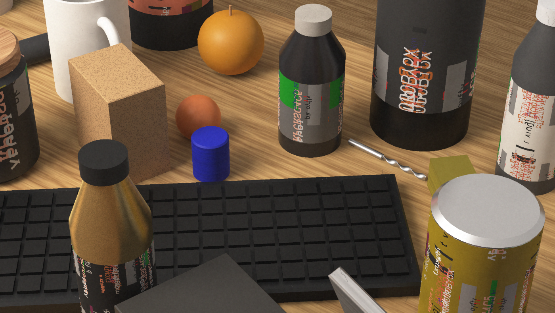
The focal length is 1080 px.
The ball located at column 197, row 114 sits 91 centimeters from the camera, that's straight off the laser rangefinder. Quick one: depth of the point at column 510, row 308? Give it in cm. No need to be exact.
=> 71
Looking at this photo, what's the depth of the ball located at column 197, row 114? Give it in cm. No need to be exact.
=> 91
